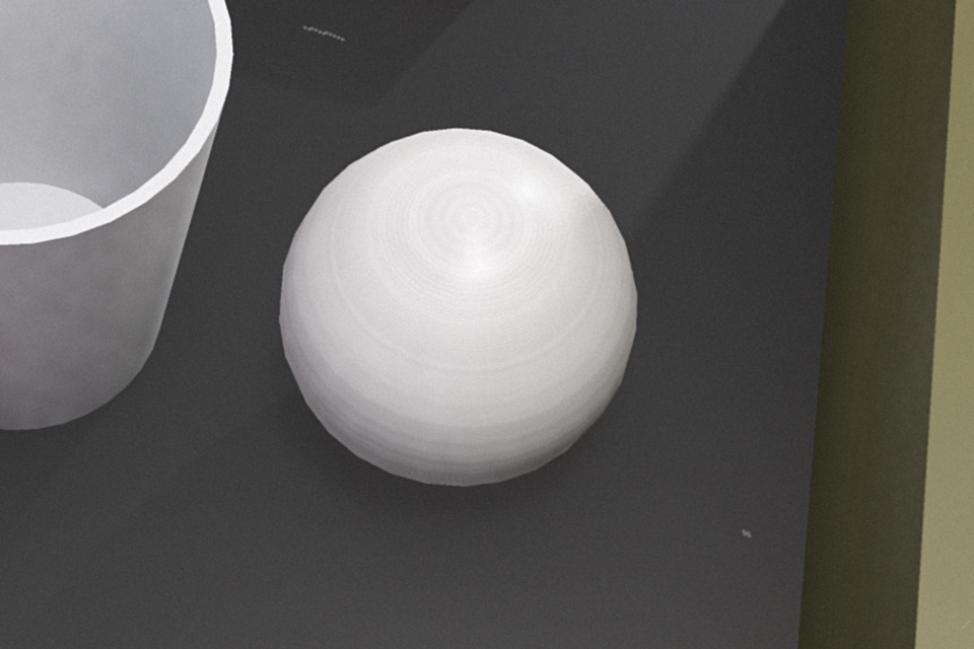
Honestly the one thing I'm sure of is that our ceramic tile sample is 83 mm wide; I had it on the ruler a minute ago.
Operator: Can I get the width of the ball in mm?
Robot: around 73 mm
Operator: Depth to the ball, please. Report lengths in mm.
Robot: around 774 mm
